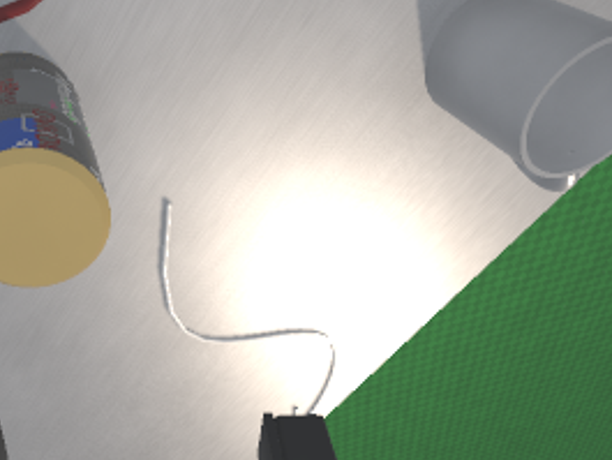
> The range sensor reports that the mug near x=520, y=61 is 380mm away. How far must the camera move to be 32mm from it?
348mm.
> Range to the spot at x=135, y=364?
488mm.
